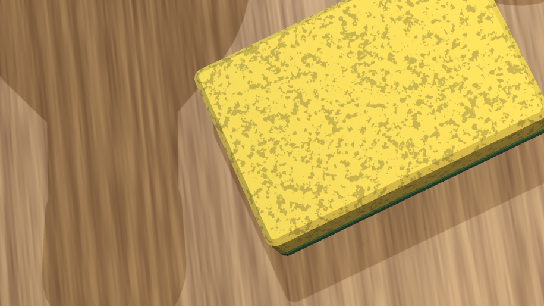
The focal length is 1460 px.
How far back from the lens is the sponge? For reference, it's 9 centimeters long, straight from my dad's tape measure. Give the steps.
True size = 9.0 cm (from the question)
Endpoints: (234, 167), (511, 34)
Size in the image = sqrt((511 - 234)**2 + (167 - 34)**2) = 307 px
Depth = focal length * true size / size in the image = 1460 * 9.0 / 307 = 42.8 cm
